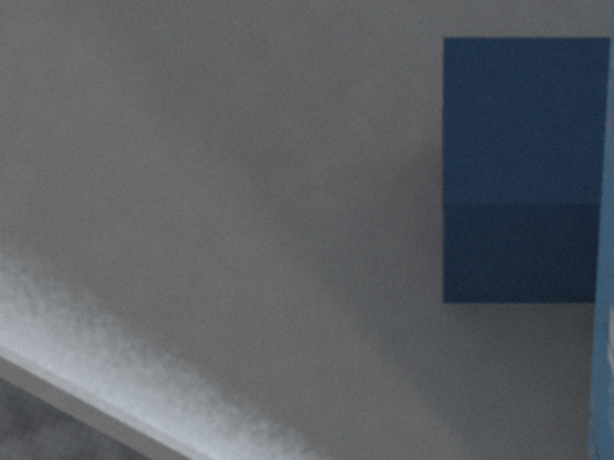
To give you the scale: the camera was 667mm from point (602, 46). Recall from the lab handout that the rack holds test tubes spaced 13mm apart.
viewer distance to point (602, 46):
667mm
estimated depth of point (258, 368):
672mm
